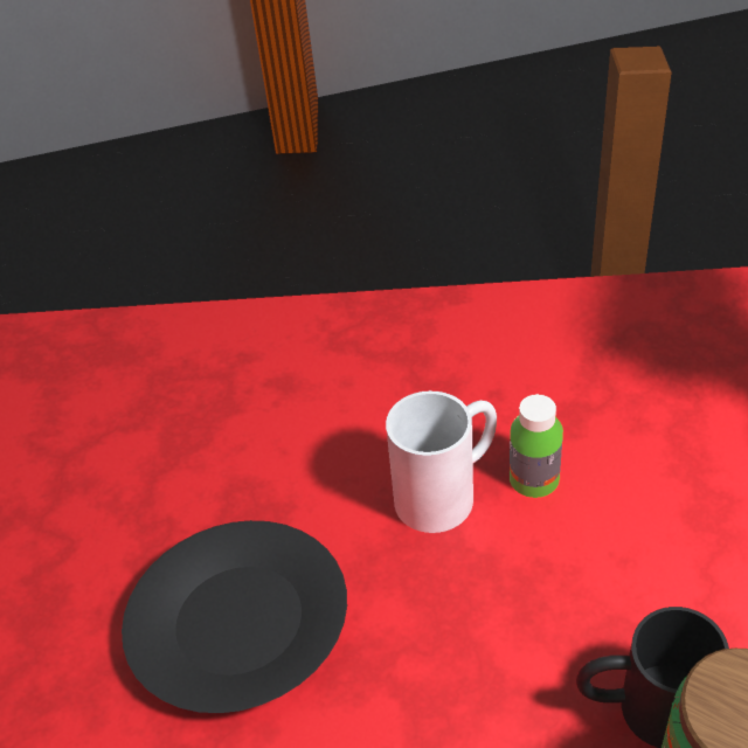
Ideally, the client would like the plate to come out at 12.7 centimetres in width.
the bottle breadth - 4.3 centimetres
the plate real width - 16.9 centimetres
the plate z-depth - 84.2 centimetres
